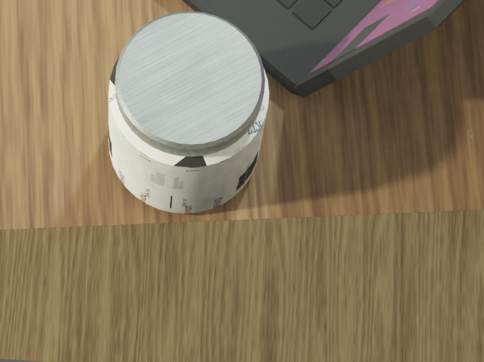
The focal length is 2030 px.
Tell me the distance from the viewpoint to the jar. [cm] It's 106.5 cm away.
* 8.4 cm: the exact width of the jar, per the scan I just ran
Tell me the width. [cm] No need to estimate: it's 8.4 cm.
